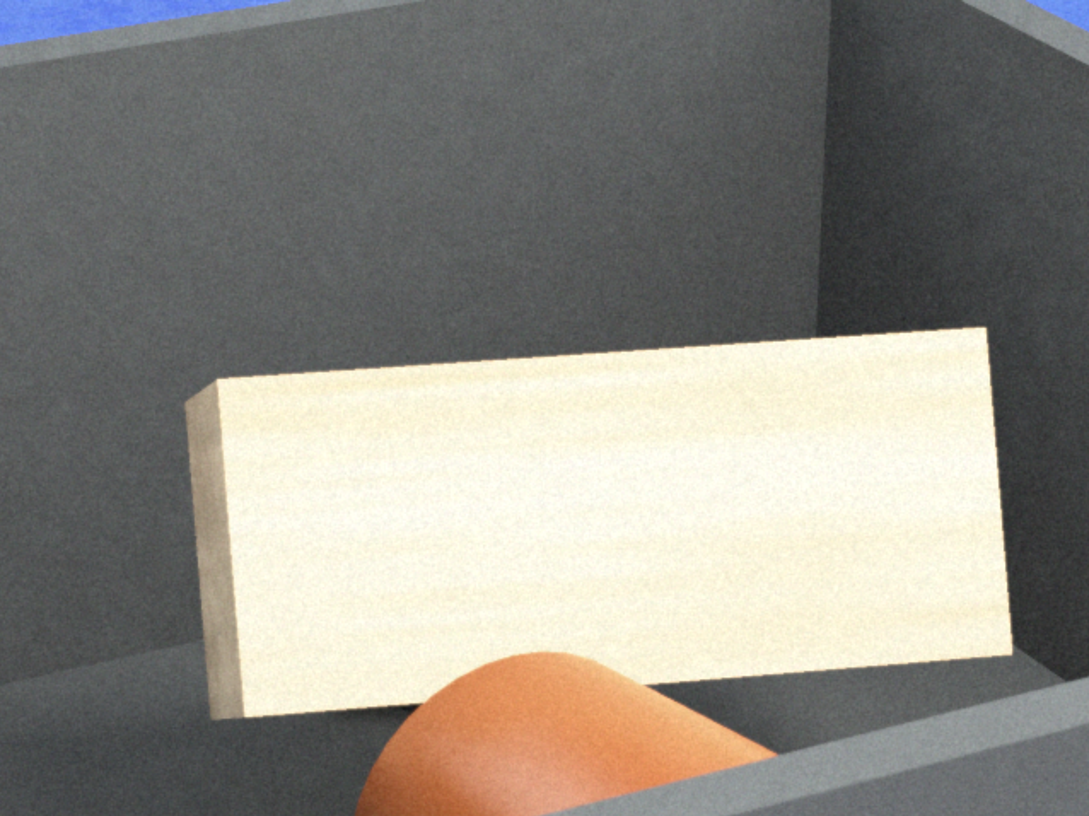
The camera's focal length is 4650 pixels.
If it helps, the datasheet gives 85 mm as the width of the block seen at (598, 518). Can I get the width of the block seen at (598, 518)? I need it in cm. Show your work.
Actual size = 8.5 cm, as given
There's nothing to calculate: the width is 8.5 cm.
